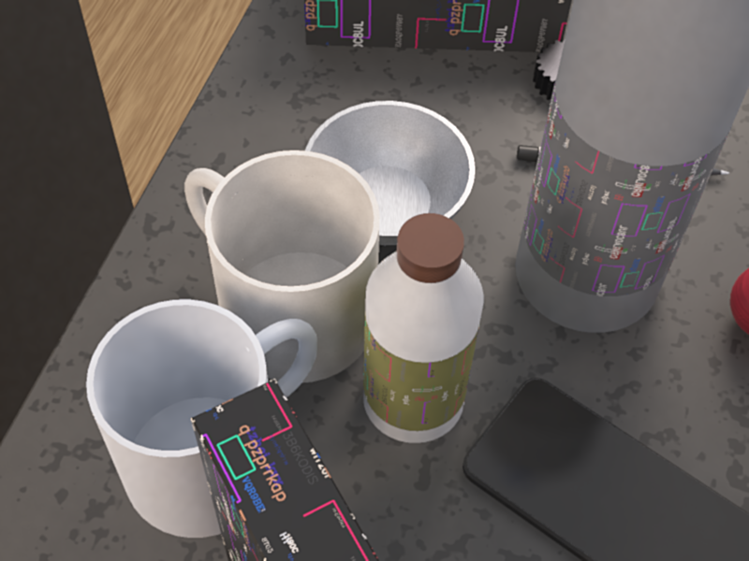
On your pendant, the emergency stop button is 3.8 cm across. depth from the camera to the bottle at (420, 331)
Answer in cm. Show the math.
Actual span ≈ 5.4 cm
Edges: (365, 326), (478, 330)
Span in the image = √((478 - 365)² + (330 - 326)²) = 113 px
Focal length ≈ 1120 px
Distance from the camera = focal length · actual span / span in the image = 1120 · 5.4 / 113 = 53.5 cm
